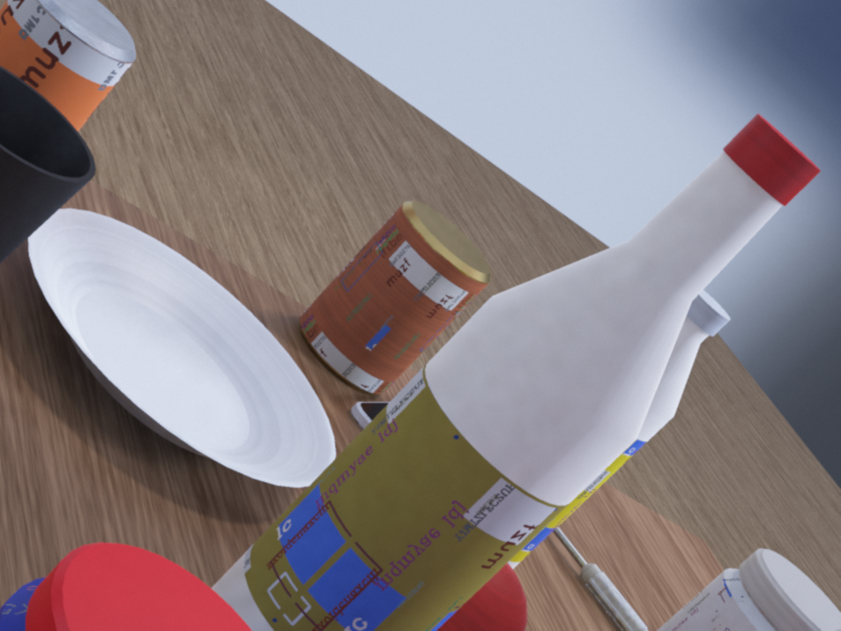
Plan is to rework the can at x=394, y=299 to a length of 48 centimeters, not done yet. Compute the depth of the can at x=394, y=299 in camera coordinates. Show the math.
Real size ~ 12.3 cm
Opposite edges: (326, 367), (458, 229)
Size in pixels = sqrt((458 - 326)**2 + (367 - 229)**2) = 191 px
Focal length ~ 1530 px
Distance = focal length * real size / size in pixels = 1530 * 12.3 / 191 = 98.5 cm
